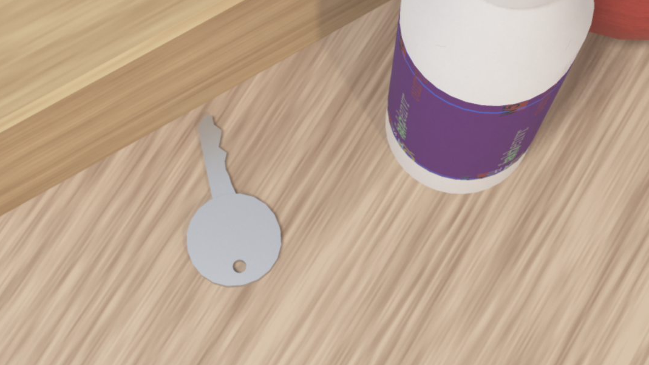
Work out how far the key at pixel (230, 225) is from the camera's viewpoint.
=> about 36 centimeters
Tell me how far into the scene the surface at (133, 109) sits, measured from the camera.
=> about 34.7 centimeters
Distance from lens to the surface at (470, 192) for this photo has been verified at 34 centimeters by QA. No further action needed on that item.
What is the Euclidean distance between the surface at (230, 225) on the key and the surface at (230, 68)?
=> about 4.3 centimeters
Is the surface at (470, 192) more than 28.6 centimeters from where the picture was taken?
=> yes
